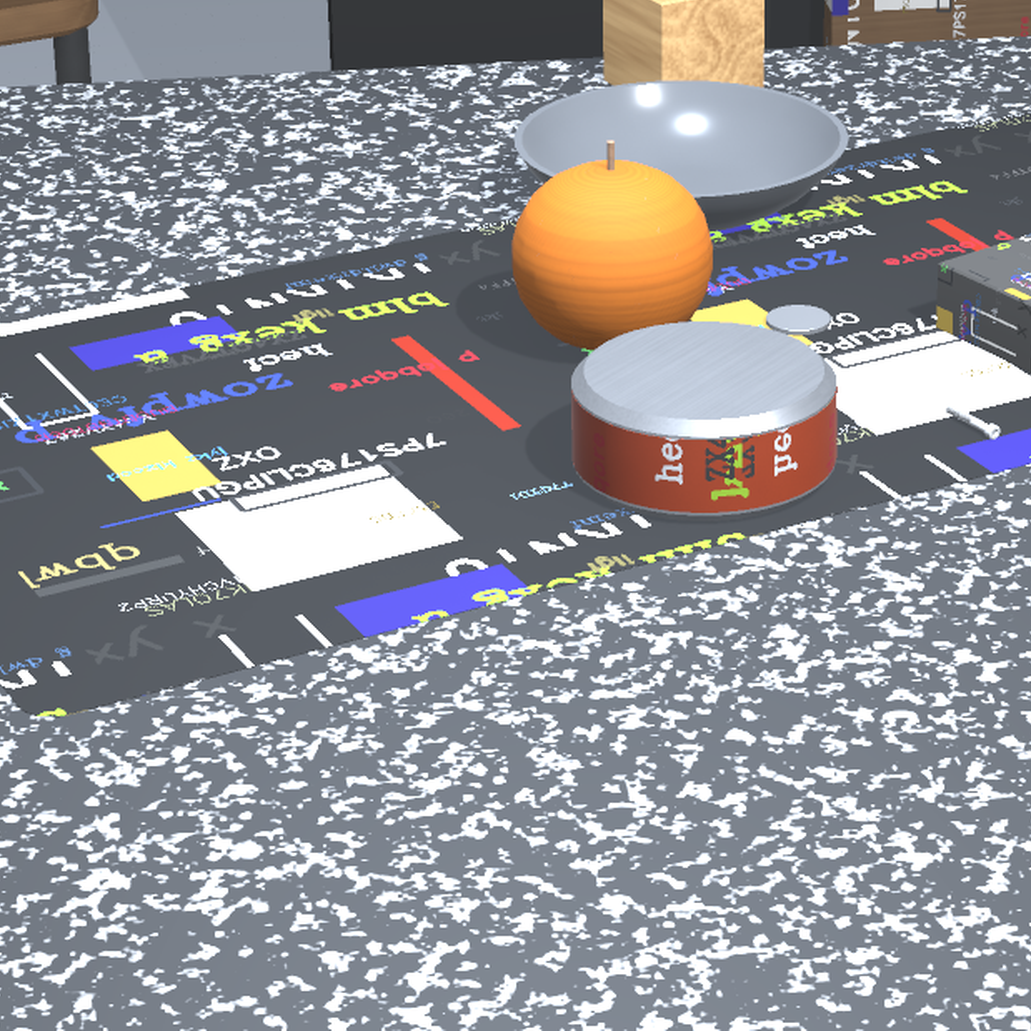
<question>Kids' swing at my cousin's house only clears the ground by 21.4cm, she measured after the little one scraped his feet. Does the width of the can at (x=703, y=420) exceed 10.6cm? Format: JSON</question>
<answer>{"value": false}</answer>
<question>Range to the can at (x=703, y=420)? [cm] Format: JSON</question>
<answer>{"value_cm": 113.4}</answer>
